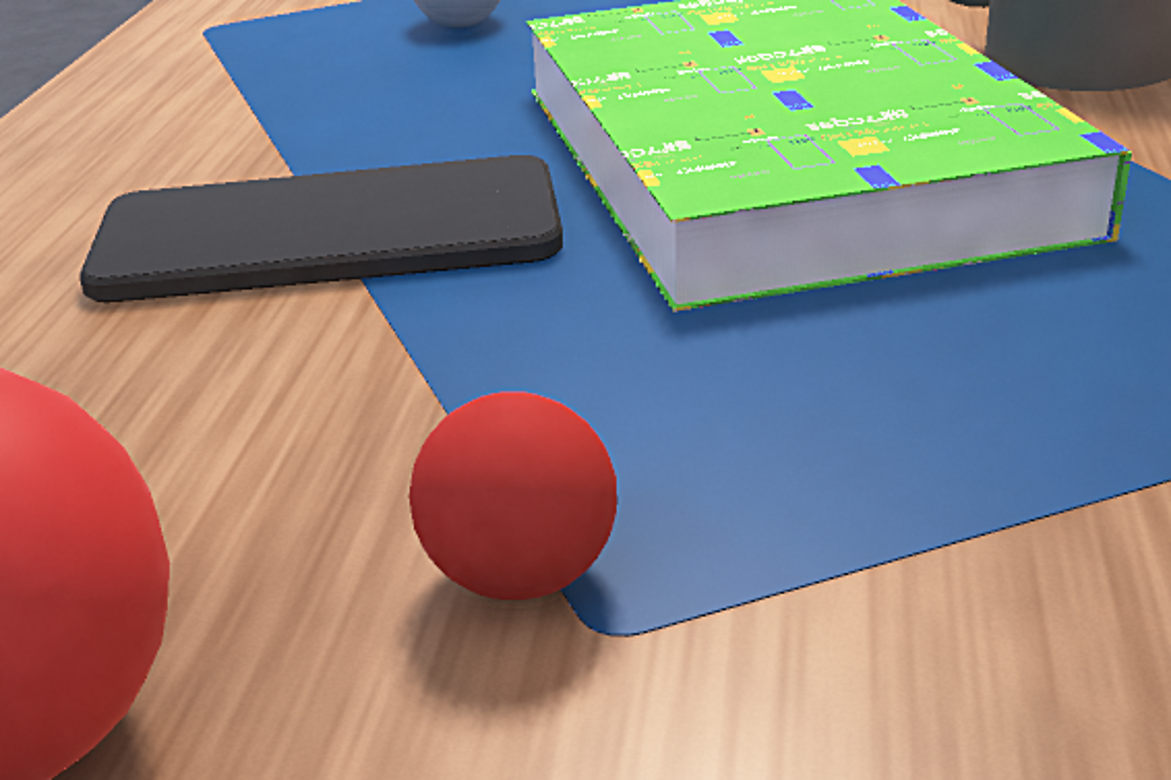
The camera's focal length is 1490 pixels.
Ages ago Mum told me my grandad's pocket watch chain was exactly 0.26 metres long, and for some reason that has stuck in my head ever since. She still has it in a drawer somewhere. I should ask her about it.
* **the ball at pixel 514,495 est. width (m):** 0.041
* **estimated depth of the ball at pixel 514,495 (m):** 0.286
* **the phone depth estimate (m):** 0.462
